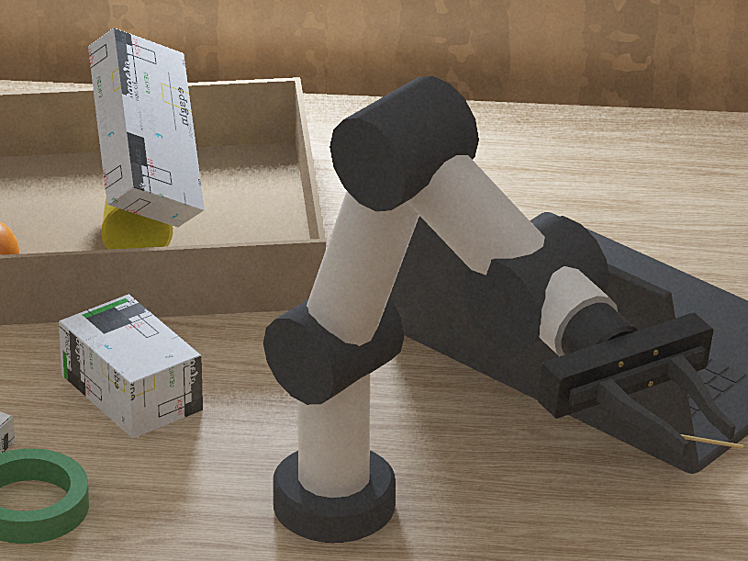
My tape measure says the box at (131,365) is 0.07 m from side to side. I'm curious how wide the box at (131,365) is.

0.07 m

